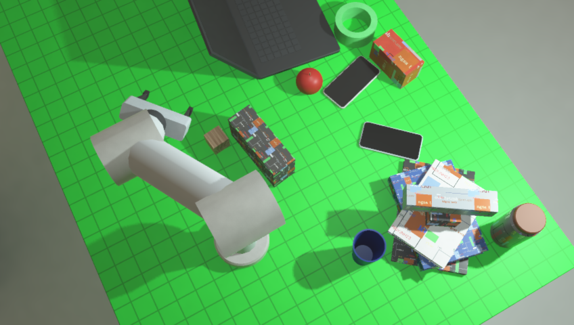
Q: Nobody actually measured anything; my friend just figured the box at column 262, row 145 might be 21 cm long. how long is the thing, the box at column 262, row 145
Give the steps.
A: Depth: about 128.4 cm
Opposite edges: (236, 113), (287, 177)
Span in pixels = sqrt((287 - 236)^2 + (177 - 113)^2) = 82 px
Focal length: about 550 px
Physical span = depth * span in pixels / focal length = 128.4 * 82 / 550 = 19.1 cm
